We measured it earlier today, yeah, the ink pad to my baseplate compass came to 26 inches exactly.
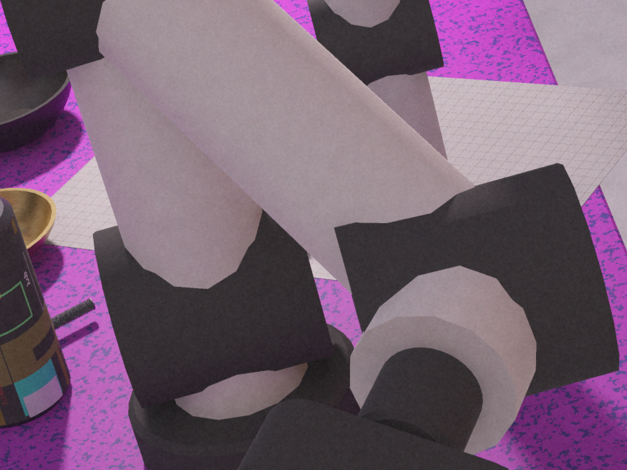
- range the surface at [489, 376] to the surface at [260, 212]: 10.3 inches
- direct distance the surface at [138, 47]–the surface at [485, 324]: 8.8 inches
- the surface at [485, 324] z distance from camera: 41.1 inches
